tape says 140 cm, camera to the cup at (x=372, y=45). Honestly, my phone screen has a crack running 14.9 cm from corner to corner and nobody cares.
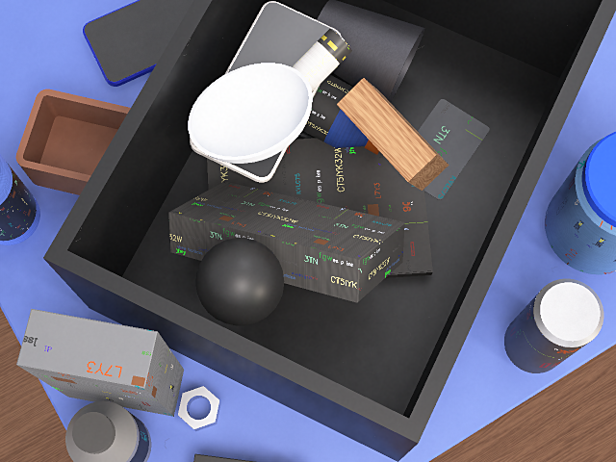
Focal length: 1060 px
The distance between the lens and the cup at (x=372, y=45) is 140 cm.
